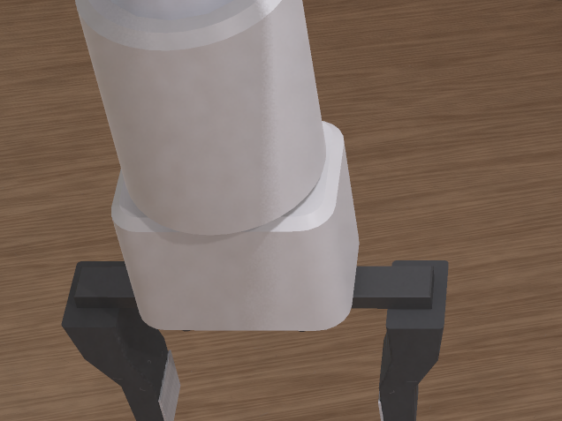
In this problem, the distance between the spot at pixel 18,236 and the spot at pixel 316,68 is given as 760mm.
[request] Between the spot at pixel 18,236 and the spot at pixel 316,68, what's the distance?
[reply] 760mm.
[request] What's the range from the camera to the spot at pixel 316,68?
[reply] 3300mm.
